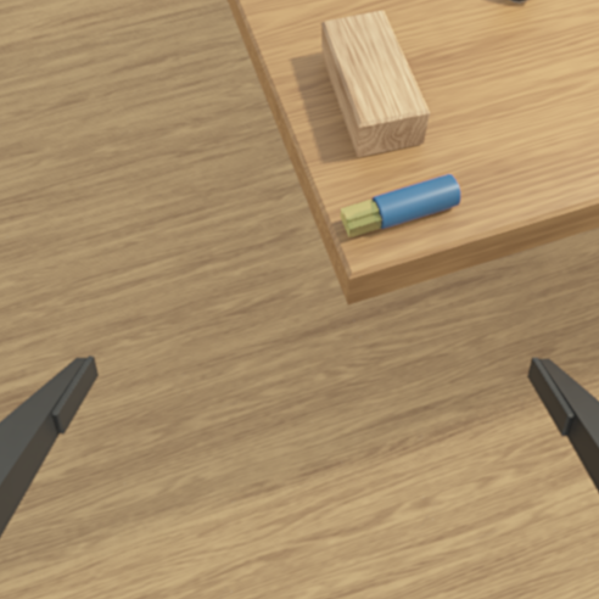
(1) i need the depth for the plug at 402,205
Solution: approximately 23 cm
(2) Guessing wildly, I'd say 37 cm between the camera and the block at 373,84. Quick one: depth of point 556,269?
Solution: approximately 103 cm
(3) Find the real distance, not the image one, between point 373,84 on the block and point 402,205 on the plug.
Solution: approximately 6.5 cm
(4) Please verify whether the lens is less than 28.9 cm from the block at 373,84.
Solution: yep
